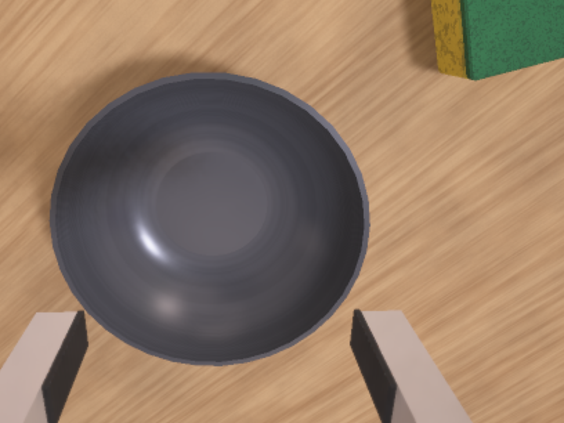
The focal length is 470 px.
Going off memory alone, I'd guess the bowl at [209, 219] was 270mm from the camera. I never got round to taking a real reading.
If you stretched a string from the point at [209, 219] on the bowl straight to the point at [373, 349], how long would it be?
176mm

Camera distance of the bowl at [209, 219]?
285mm

